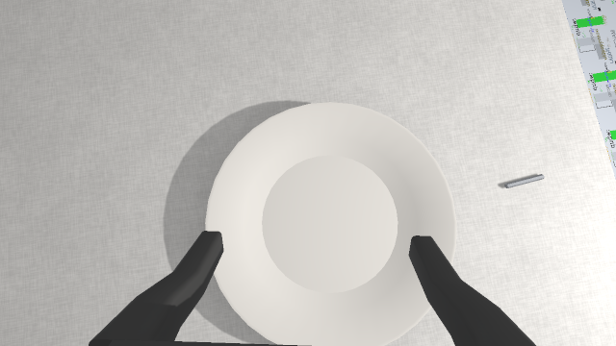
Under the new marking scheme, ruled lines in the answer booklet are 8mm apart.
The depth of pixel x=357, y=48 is 348mm.
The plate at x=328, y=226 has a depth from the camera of 316mm.
